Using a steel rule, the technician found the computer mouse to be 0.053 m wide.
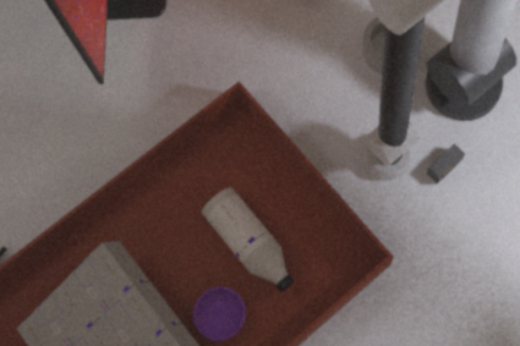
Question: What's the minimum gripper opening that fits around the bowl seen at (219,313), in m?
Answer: The bowl seen at (219,313) measures 0.08 m across.

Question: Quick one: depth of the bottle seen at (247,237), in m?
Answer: Along the camera's viewing axis, the bottle seen at (247,237) is 1.44 m out.

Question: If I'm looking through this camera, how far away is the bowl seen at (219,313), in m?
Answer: In camera coordinates, the bowl seen at (219,313) has a depth of 1.45 m.

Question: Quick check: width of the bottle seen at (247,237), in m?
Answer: The bottle seen at (247,237) has a width of 0.06 m.

